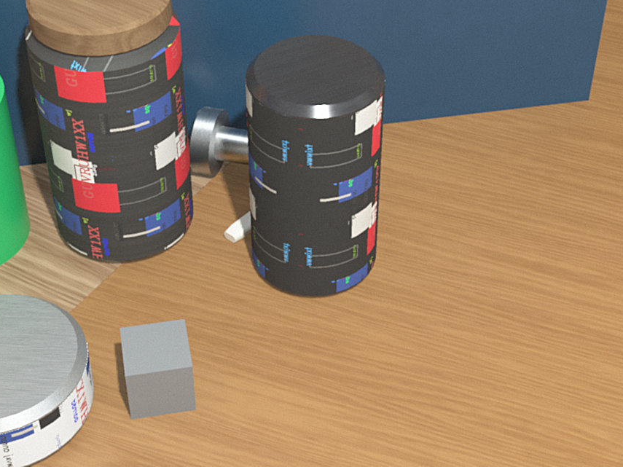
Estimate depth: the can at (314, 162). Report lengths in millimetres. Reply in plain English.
The can at (314, 162) sits about 582 mm away.
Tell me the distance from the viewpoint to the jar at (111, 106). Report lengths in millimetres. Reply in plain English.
Around 589 mm.
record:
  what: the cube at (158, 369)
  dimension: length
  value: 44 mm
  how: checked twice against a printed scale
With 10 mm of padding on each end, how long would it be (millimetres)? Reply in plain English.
That would be 64 mm.
